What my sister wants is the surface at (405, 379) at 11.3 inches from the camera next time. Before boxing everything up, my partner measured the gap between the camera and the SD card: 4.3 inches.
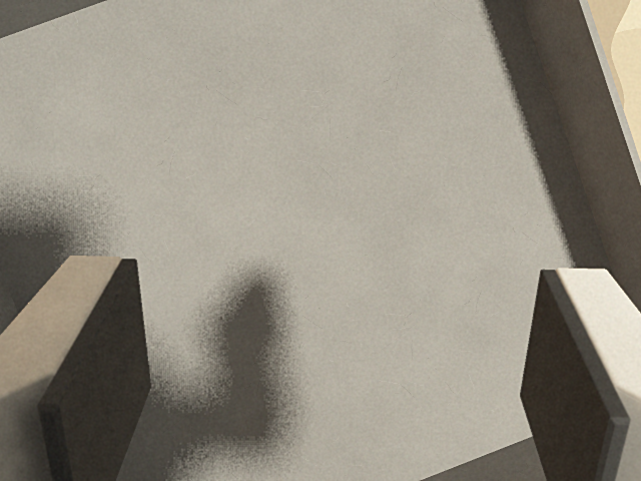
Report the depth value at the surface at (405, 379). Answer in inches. 9.4 inches
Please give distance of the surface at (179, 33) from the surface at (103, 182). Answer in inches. 2 inches
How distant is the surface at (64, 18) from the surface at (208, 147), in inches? 2.3 inches
